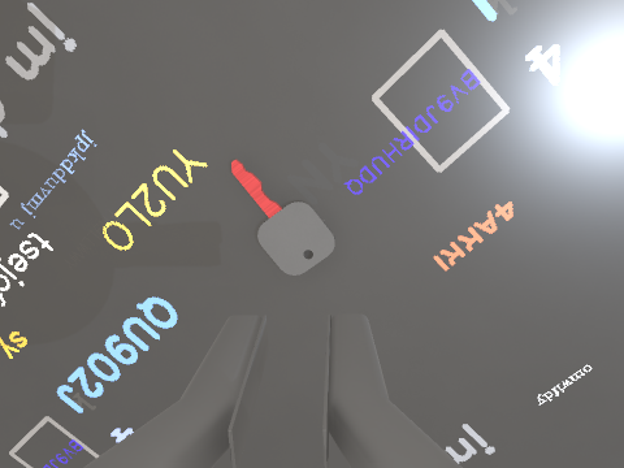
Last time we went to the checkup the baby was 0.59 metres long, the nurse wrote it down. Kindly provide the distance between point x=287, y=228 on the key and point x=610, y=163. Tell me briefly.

Straight line: 0.124 metres.

